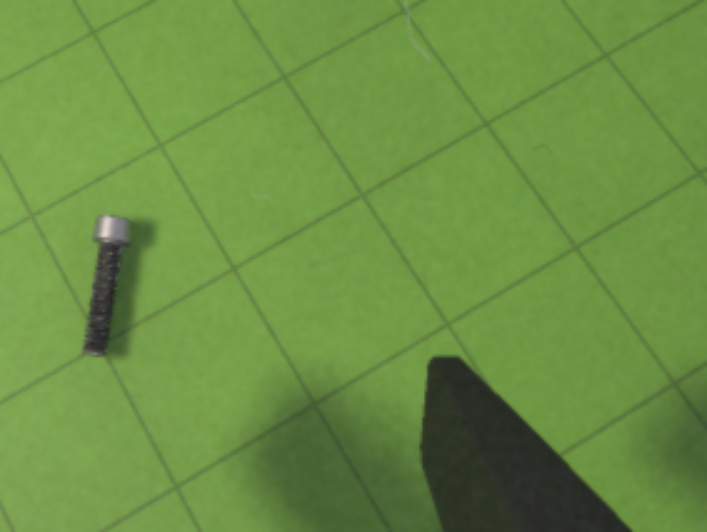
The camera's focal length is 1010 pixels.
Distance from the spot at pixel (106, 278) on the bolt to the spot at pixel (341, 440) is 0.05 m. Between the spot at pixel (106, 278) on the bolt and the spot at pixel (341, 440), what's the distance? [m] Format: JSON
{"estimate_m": 0.05}
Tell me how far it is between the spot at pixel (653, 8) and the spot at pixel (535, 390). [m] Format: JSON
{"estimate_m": 0.08}
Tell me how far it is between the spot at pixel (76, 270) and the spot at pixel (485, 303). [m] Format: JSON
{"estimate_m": 0.08}
